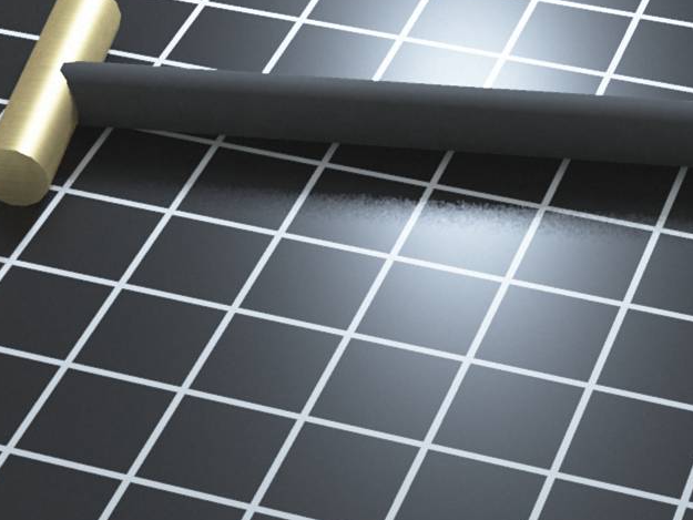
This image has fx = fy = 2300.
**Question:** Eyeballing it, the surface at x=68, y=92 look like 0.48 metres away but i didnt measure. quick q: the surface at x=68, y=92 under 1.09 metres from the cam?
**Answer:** Yes.

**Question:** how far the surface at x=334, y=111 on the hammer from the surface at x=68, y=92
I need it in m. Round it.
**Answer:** About 0.1 metres.

